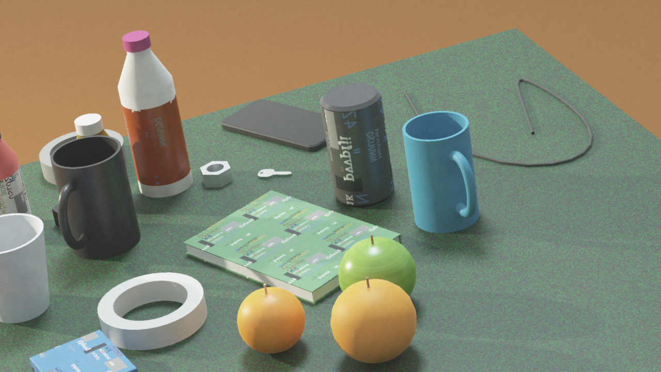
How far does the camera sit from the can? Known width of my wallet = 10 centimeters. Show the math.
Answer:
Physical span ≈ 6.6 cm
Edges: (327, 149), (387, 140)
Span in the image = sqrt((387 - 327)^2 + (149 - 140)^2) = 61 px
Focal length ≈ 1850 px
Depth = focal length * physical span / span in the image = 1850 * 6.6 / 61 = 200.2 cm
